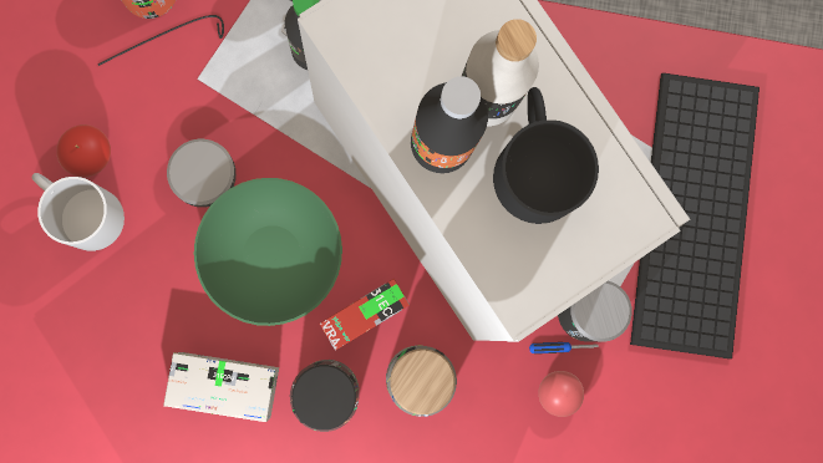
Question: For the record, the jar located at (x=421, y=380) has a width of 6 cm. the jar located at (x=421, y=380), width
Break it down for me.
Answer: True span = 6.0 cm (as stated)
No estimate is needed, so the answer is 6.0 cm.
